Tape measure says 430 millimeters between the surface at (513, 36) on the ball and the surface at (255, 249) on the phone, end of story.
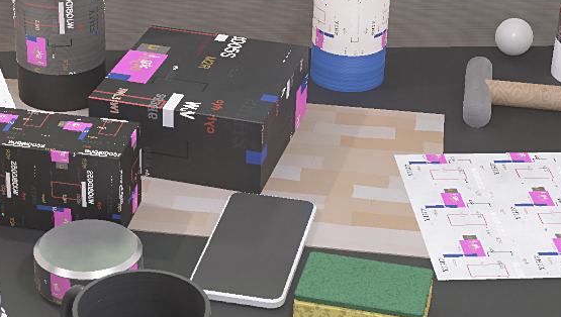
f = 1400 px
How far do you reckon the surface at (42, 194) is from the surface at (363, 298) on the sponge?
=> Straight line: 254 millimeters.
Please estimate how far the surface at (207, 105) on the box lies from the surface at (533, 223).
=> It comes to 263 millimeters.
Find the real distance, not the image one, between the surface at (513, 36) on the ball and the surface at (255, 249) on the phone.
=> I get 430 millimeters.
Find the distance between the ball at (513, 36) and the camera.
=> The camera is 1315 millimeters from the ball at (513, 36).
